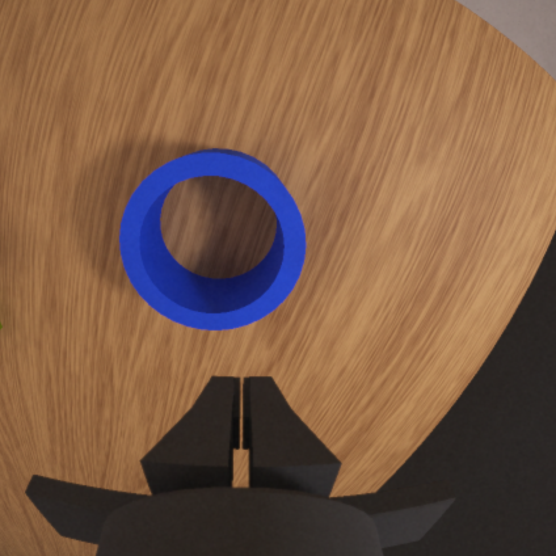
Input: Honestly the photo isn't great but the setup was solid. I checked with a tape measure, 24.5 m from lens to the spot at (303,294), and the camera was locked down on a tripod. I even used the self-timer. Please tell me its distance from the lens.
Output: I think there's been a mix-up: it looks like 24.5 cm, not 24.5 m.
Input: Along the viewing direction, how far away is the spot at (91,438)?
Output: about 29.5 cm
